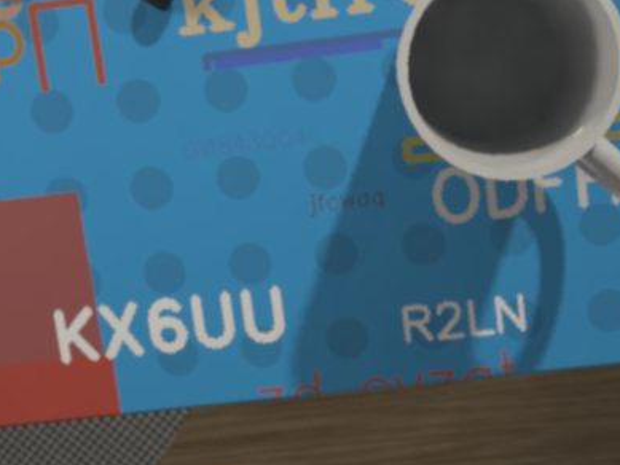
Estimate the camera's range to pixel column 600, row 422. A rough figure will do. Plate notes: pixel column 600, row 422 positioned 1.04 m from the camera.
1.04 m
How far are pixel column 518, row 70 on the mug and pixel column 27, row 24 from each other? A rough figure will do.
0.21 m
